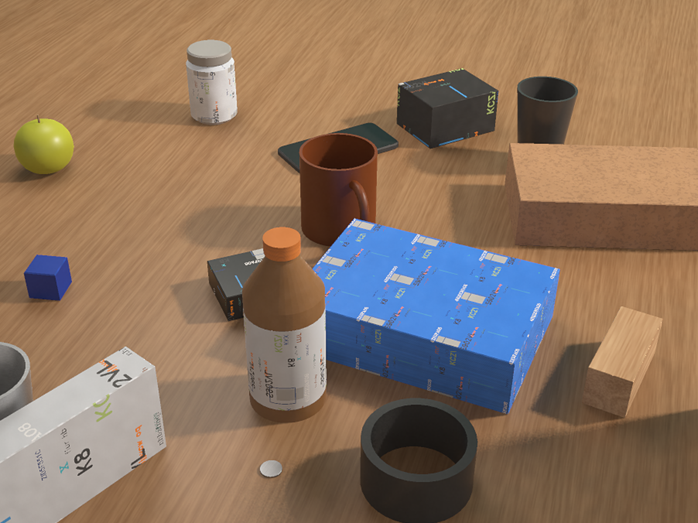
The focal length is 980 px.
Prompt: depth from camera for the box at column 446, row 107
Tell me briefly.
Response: Roughly 123.6cm from the viewpoint.

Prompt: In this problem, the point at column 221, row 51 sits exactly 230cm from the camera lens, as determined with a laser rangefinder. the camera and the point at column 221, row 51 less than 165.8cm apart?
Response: nope

